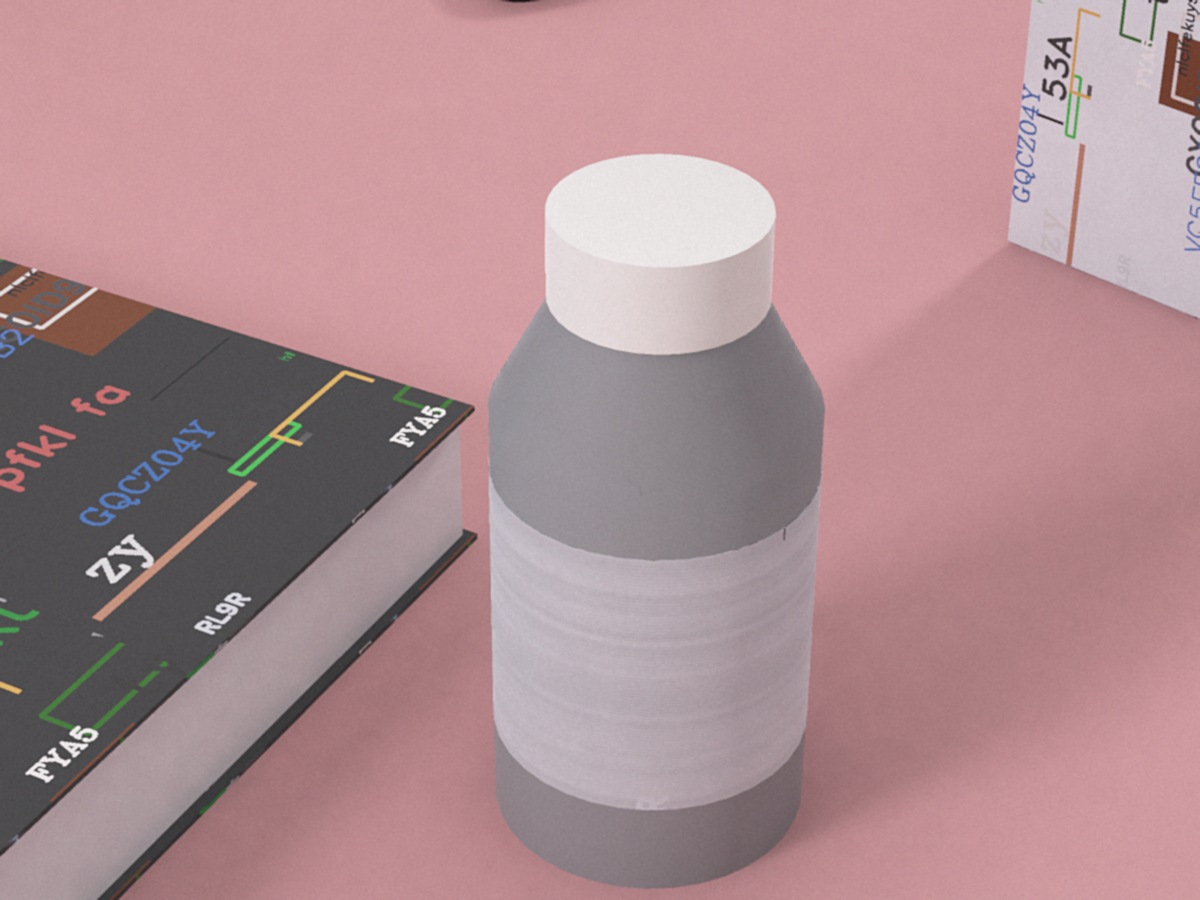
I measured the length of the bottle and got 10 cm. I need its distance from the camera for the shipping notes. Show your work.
Physical size = 10.0 cm (your figure)
Edge pixels: (656, 154), (656, 888)
Apparent size = 888 - 154 = 734 px
Focal length ≈ 2810 px
Depth = focal length × physical size / apparent size = 2810 × 10.0 / 734 = 38.3 cm
